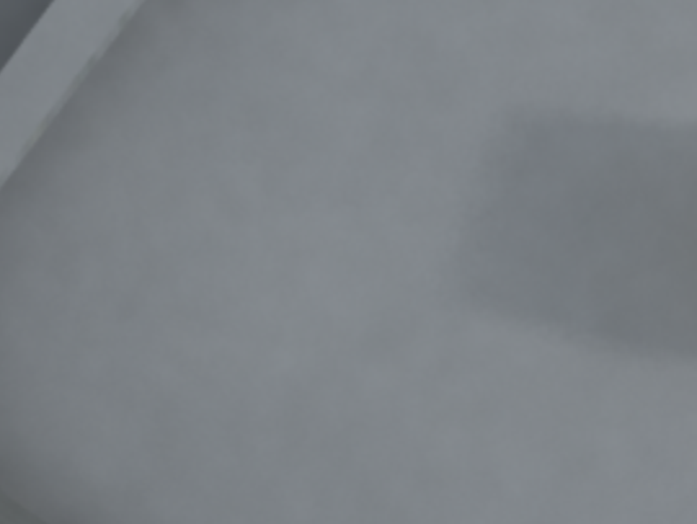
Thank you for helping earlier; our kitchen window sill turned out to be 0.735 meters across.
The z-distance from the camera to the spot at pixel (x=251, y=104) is 0.201 meters.
